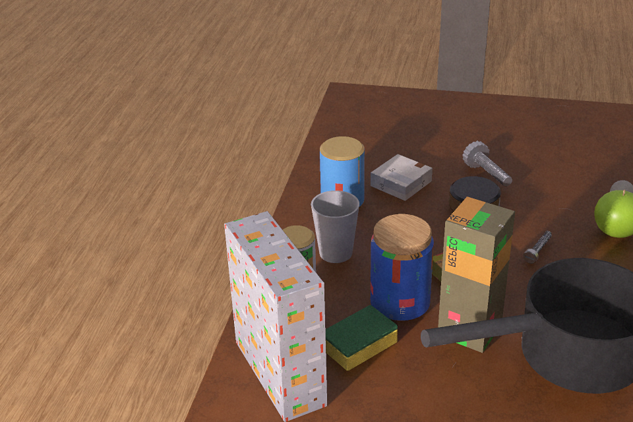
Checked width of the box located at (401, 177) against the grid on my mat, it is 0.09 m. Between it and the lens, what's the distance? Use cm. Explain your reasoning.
True size ~ 9.0 cm (given)
Edges: (377, 168), (423, 186)
Size in pixels = sqrt((423 - 377)**2 + (186 - 168)**2) = 49 px
Focal length ~ 920 px
Depth = focal length * true size / size in pixels = 920 * 9.0 / 49 = 169.0 cm
